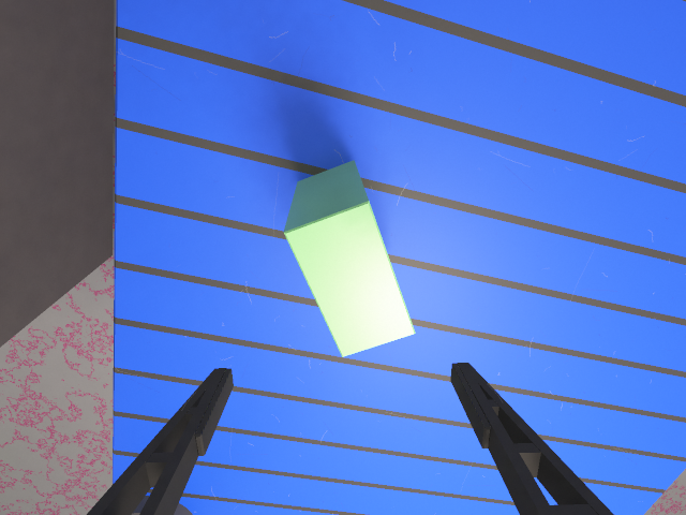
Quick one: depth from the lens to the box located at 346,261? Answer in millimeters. 182 mm.
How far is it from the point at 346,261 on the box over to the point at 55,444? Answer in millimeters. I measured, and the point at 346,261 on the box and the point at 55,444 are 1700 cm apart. 1700 cm can't be right. It looks like about 1697 mm.
